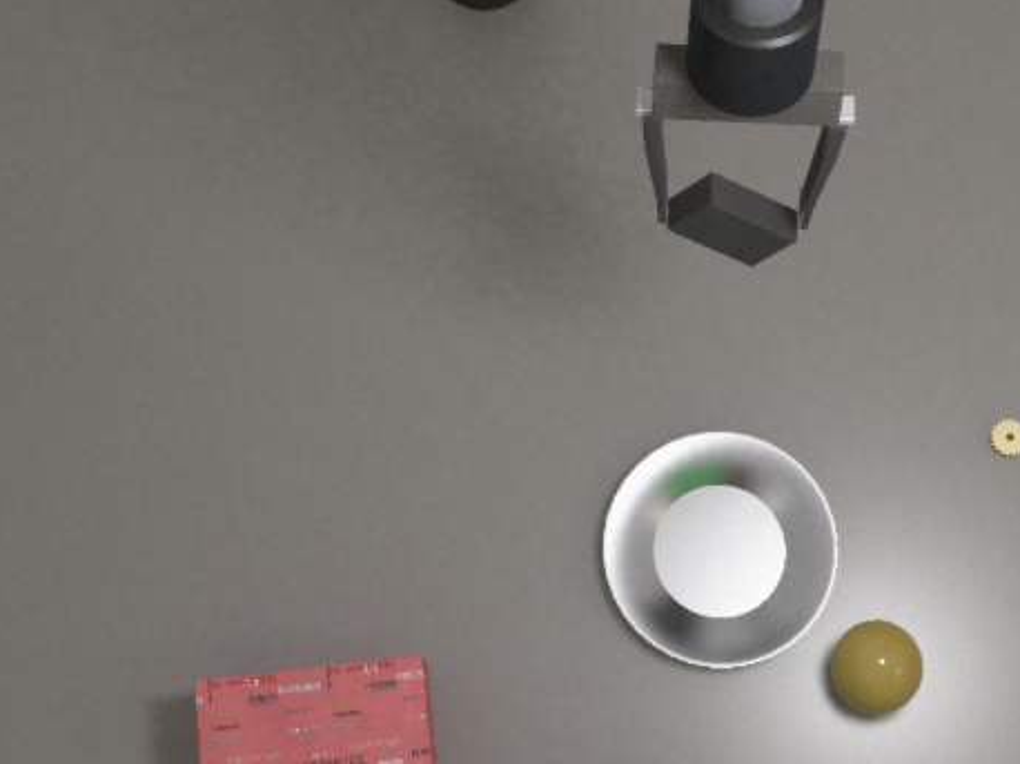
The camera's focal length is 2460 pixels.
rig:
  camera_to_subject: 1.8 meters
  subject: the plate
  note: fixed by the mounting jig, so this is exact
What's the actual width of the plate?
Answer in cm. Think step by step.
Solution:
Depth ≈ 180.0 cm (your figure)
Edge pixels: (604, 549), (836, 549)
Size in the image = 836 - 604 = 232 px
Actual size = depth × size in the image / focal length = 180.0 × 232 / 2460 = 17.0 cm
